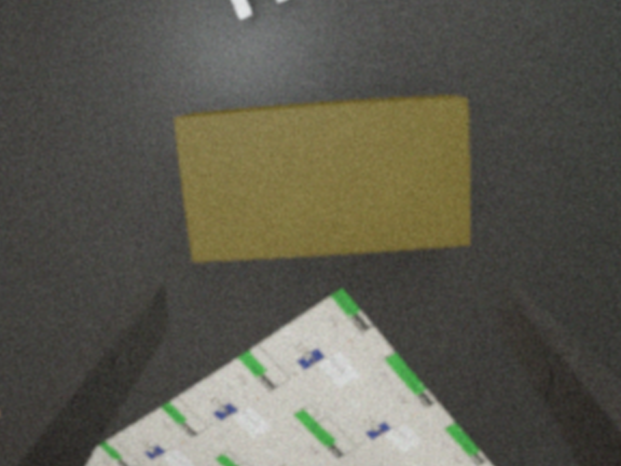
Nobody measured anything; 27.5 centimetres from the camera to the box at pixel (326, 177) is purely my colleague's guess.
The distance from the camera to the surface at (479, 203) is 29.6 centimetres.
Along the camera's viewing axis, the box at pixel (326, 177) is 25.9 centimetres out.
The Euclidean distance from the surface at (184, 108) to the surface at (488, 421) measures 29.4 centimetres.
